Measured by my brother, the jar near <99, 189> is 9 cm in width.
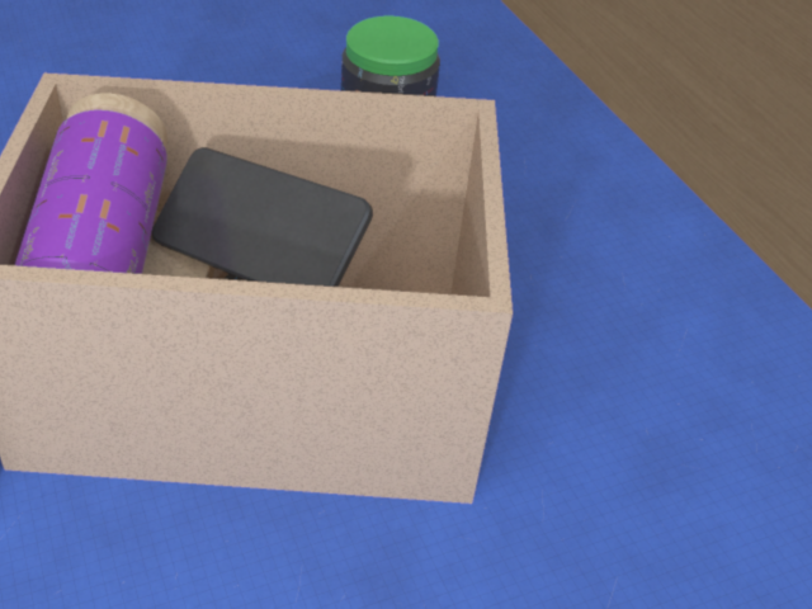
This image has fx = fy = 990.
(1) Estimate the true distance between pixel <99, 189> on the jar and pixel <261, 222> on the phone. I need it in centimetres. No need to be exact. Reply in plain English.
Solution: Straight-line distance, pixel <99, 189> on the jar to pixel <261, 222> on the phone: 13 cm.
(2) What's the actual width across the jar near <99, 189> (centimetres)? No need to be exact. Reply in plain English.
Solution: Measured across, the jar near <99, 189> comes to 9 cm.
